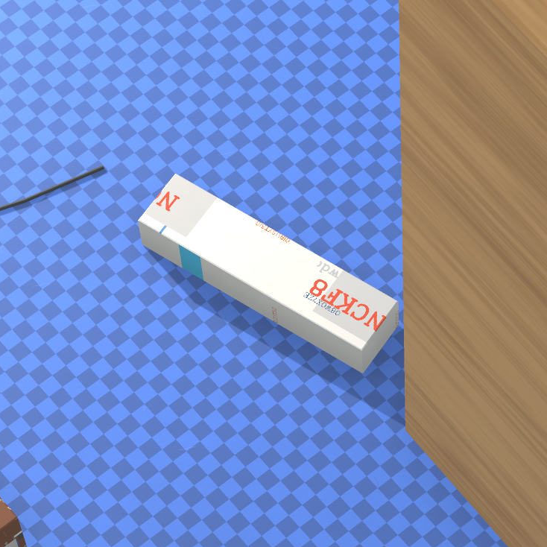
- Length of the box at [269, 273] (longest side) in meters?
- Maybe 0.2 m.
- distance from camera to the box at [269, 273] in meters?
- Close to 2.05 m.
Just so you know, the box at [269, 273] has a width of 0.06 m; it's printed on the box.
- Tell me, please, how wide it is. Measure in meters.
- 0.06 m, as you mentioned.
